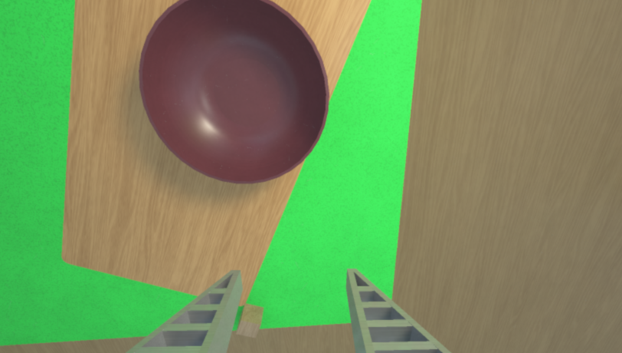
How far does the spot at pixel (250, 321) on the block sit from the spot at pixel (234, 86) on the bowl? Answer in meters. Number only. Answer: 0.335
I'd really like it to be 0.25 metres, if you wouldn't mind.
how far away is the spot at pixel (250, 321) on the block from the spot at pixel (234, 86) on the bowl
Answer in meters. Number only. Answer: 0.335
